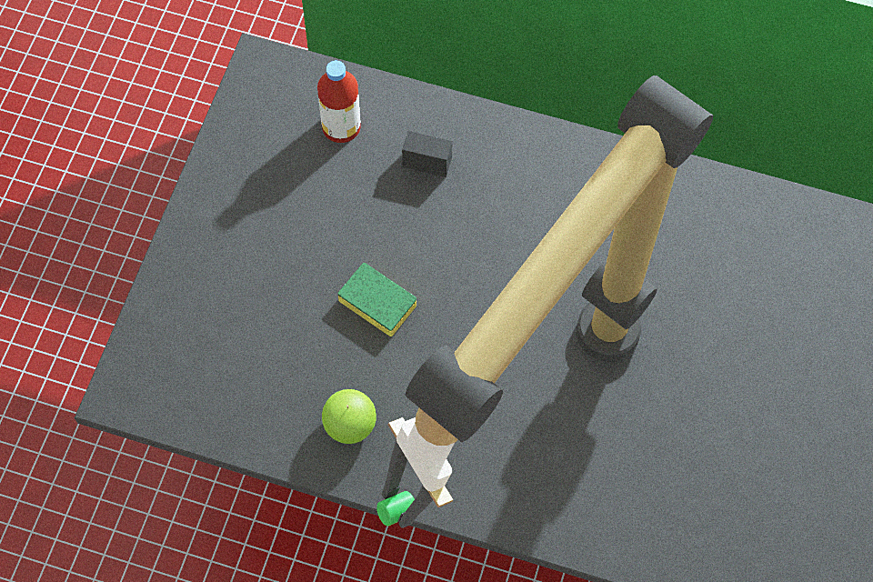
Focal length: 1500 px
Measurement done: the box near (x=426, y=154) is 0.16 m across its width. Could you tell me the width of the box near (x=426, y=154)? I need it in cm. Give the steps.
Physical size = 16.0 cm (given)
Answer: 16.0 cm
